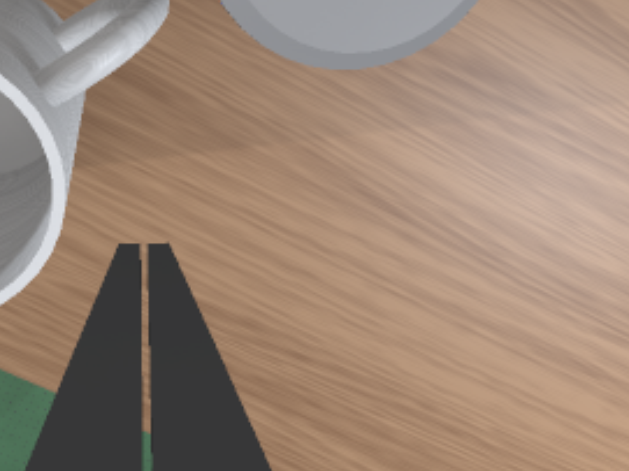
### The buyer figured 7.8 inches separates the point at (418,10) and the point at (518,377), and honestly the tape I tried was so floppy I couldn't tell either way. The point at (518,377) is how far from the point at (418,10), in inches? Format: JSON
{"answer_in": 9.6}

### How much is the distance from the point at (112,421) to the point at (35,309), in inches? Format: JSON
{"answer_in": 8.9}

